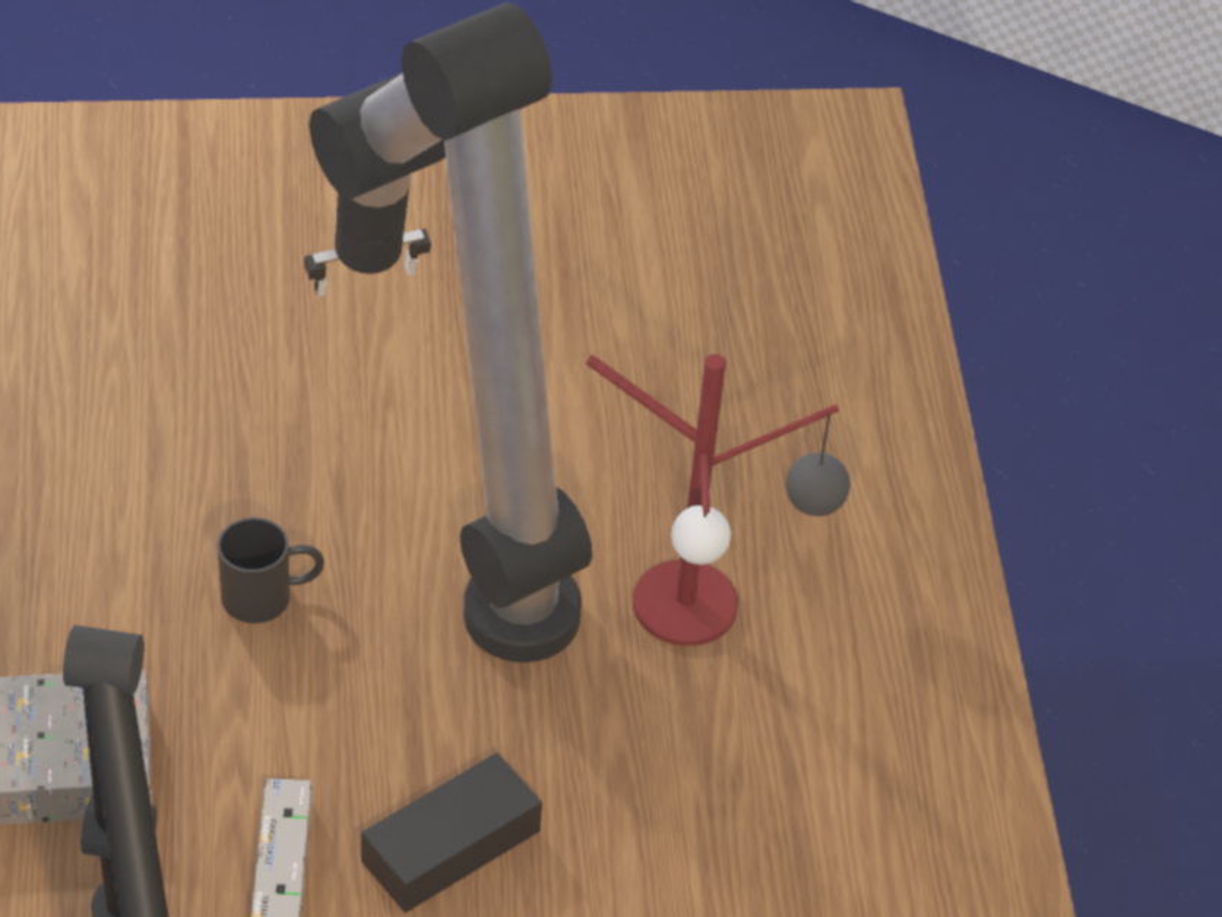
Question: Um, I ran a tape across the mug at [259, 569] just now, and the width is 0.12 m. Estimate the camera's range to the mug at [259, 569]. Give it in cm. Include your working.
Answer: Actual size = 12.0 cm (given)
Edge pixels: (222, 532), (290, 598)
Apparent size = √((290 - 222)² + (598 - 532)²) = 95 px
Focal length ≈ 2990 px
Distance from the camera = focal length × actual size / apparent size = 2990 × 12.0 / 95 = 377.7 cm
